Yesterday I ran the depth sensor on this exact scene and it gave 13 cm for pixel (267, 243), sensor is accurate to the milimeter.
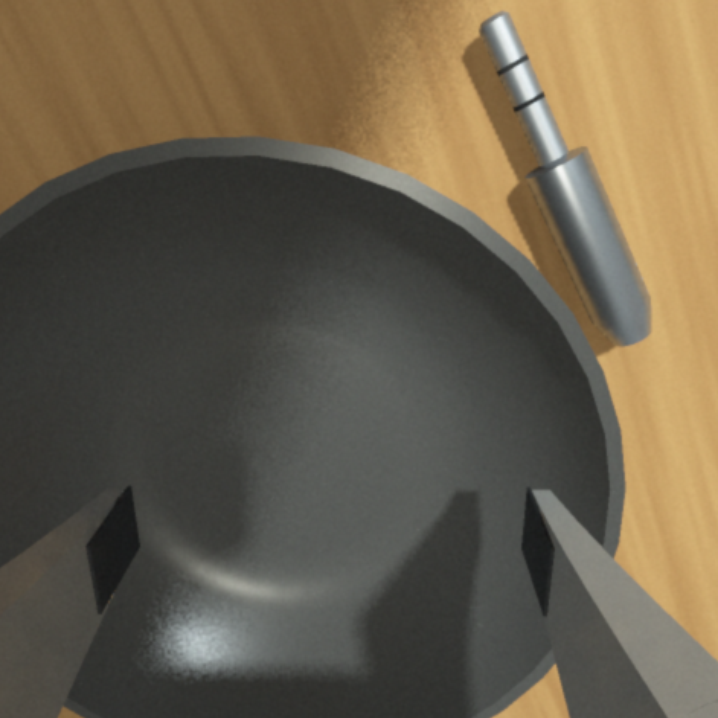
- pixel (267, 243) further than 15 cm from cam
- No
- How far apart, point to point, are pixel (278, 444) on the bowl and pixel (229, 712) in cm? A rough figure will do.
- 7 cm
